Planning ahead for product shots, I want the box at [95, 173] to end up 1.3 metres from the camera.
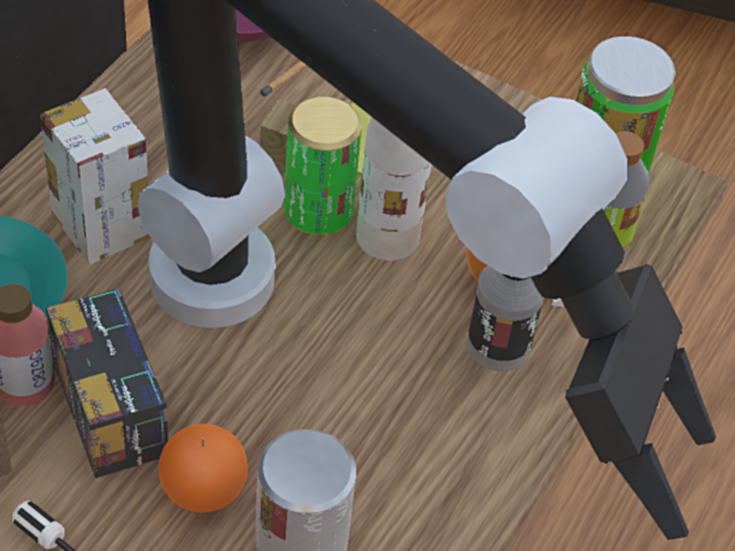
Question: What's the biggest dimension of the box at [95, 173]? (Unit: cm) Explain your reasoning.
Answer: Distance ≈ 140.9 cm
Endpoints: (88, 95), (108, 254)
Apparent span = √((108 − 88)² + (254 − 95)²) = 160 px
Focal length ≈ 1580 px
Actual span = distance × apparent span ÷ focal length = 140.9 × 160 ÷ 1580 = 14.3 cm
